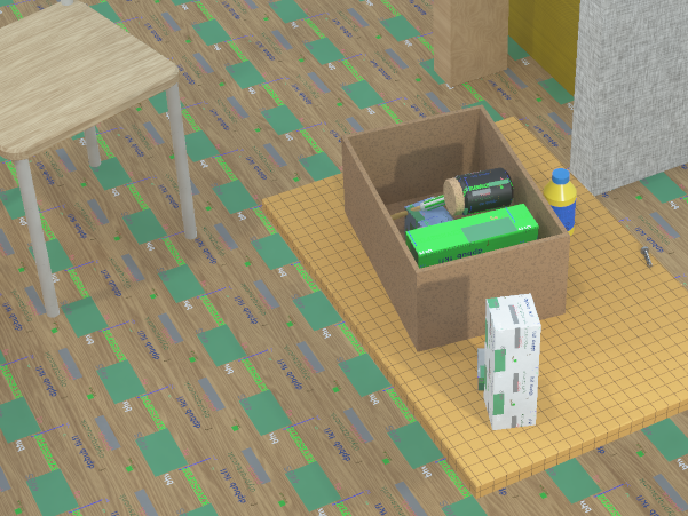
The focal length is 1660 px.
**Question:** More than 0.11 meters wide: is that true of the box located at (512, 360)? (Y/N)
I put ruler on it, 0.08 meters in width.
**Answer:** N

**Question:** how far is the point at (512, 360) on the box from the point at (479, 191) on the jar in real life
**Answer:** 0.38 meters

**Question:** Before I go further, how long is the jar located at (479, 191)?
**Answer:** 0.11 meters

